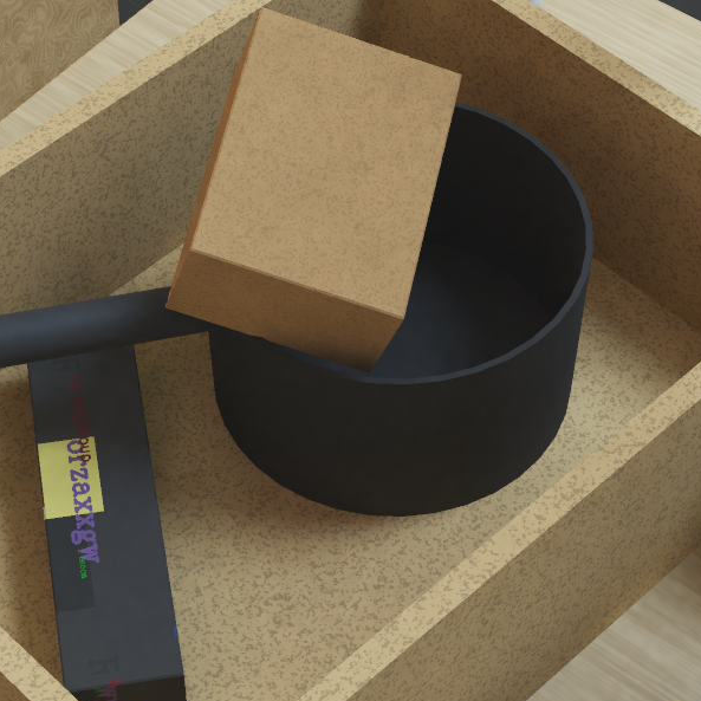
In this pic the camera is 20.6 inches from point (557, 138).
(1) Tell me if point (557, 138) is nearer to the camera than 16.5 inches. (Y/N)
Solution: N.
